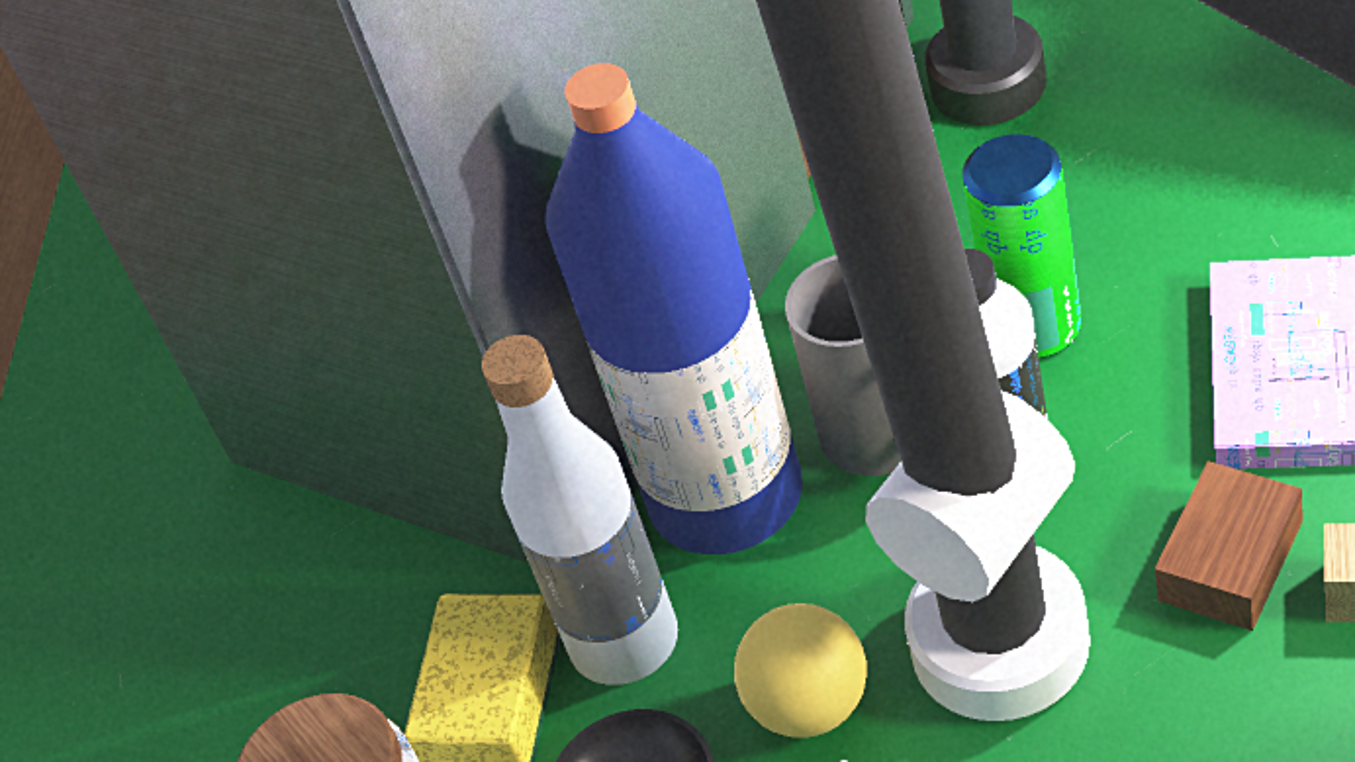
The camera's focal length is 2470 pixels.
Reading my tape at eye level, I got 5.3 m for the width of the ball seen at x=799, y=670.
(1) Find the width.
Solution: Roughly 0.07 m. The 5.3 m figure must have the wrong number or unit.
